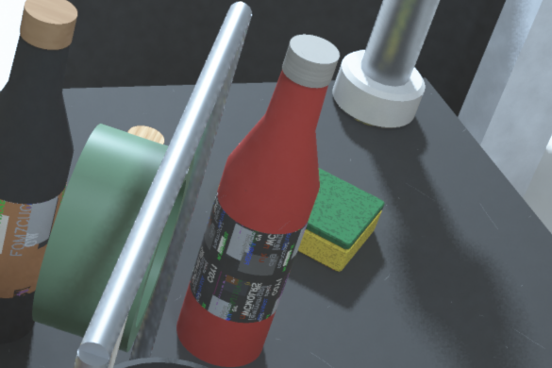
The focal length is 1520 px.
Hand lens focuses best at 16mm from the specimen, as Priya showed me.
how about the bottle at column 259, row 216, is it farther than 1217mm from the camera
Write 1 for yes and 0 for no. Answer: 0
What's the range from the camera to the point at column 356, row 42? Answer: 2320mm
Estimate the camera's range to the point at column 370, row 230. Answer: 1143mm
